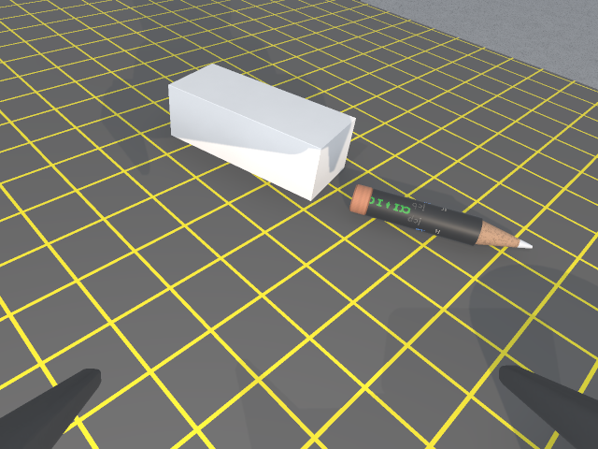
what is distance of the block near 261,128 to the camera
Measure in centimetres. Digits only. 30.9
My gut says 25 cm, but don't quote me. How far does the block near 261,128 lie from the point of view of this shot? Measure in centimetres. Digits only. 30.9
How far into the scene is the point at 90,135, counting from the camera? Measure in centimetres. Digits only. 34.6
